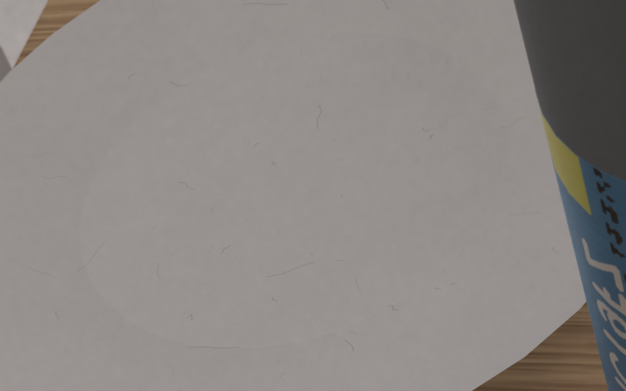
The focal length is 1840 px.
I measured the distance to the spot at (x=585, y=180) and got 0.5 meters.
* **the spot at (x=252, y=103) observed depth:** 0.87 meters
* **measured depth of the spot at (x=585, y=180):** 0.5 meters
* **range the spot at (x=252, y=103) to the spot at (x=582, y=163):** 0.39 meters
